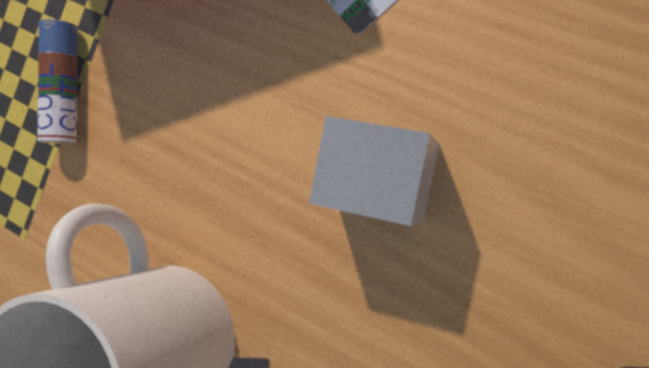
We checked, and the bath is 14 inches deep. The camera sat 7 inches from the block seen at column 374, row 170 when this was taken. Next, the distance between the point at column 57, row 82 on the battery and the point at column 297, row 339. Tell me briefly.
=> Straight line: 6 inches.
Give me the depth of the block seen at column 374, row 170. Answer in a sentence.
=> That's given as 7 inches.
